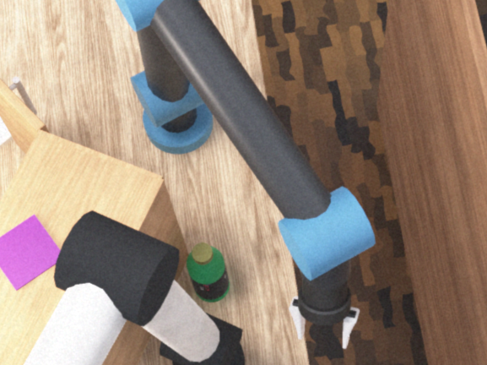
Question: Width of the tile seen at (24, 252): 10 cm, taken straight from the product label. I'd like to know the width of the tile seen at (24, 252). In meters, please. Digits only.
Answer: 0.1

